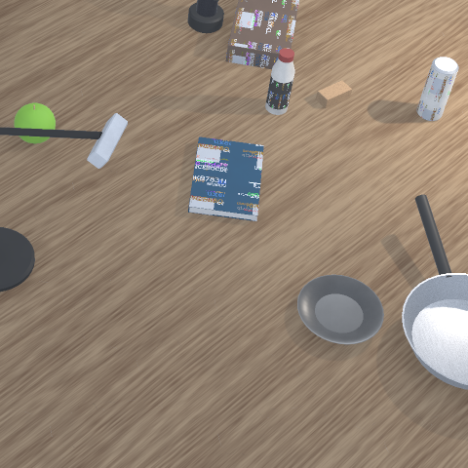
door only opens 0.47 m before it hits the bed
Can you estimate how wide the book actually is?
0.13 m

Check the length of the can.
0.14 m

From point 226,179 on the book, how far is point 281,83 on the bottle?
0.25 m

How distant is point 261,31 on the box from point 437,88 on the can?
0.4 m

